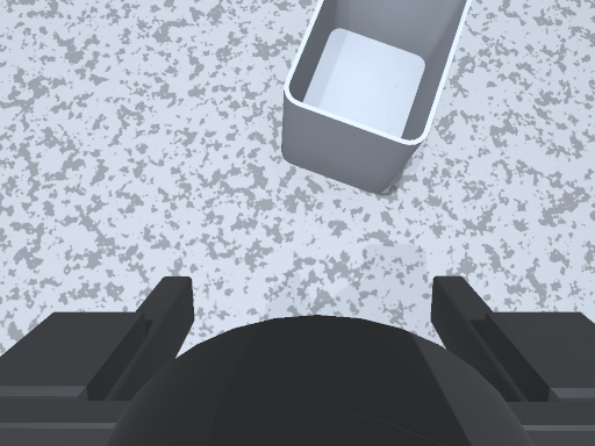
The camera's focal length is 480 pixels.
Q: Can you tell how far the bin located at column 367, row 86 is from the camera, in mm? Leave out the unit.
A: 348
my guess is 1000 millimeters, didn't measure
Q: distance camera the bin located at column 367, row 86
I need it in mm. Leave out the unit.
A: 348
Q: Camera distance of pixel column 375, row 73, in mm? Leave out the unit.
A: 351
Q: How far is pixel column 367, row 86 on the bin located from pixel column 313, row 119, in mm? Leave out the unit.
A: 110
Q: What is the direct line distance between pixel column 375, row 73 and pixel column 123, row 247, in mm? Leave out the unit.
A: 217
